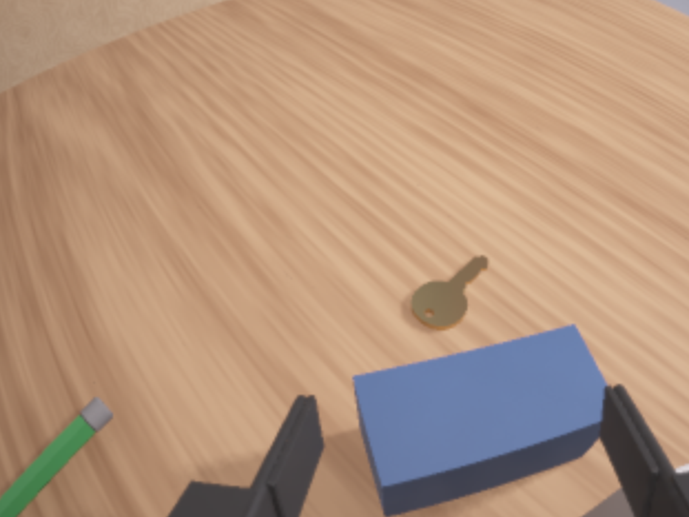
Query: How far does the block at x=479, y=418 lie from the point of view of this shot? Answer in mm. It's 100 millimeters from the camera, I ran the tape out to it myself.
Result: 100 millimeters
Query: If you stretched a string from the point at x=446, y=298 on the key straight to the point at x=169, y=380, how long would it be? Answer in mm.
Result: 87 millimeters
